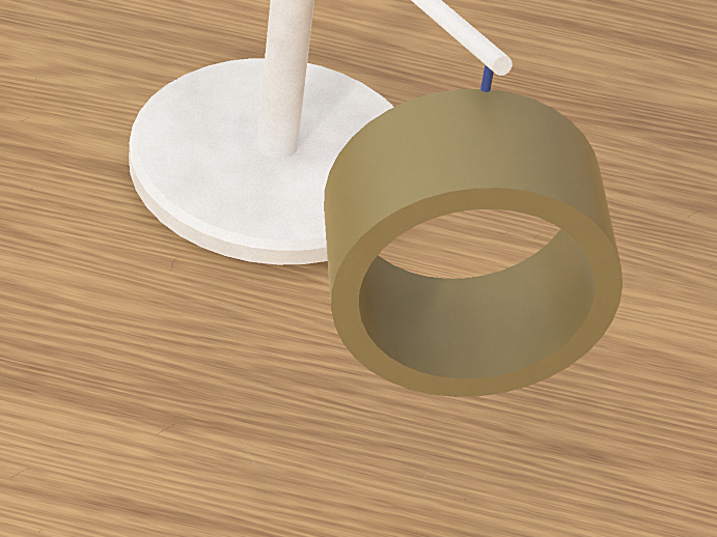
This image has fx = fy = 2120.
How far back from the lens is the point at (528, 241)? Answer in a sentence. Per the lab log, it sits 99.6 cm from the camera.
The stated value is 99.6 cm.
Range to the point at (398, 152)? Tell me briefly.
74.3 cm.
